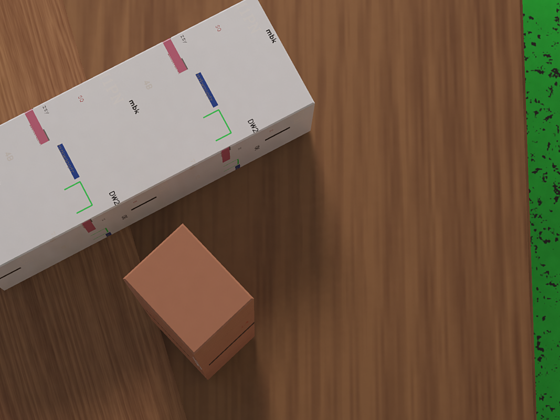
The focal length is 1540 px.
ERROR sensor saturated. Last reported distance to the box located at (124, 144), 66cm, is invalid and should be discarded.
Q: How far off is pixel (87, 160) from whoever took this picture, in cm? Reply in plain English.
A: Along the camera's viewing axis, pixel (87, 160) is 82.8cm out.
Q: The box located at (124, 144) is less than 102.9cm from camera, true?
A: Yes.
